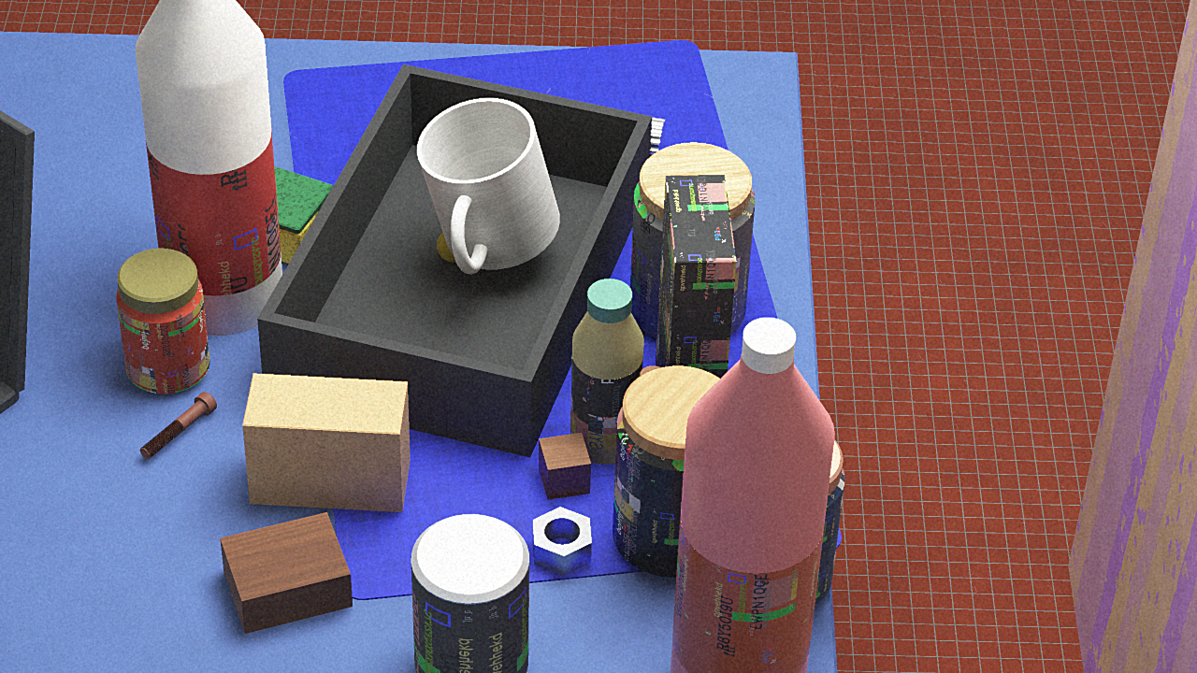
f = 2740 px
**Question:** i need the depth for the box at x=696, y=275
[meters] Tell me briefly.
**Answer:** The z-distance from the camera to the box at x=696, y=275 is 1.81 m.

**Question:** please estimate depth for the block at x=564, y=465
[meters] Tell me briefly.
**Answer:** The distance from the camera to the block at x=564, y=465 is 1.87 m.

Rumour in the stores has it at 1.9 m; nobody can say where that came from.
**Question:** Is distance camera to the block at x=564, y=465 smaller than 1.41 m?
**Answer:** no

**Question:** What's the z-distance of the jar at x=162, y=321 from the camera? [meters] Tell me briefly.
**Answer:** The camera is separated from the jar at x=162, y=321 by 1.9 m.

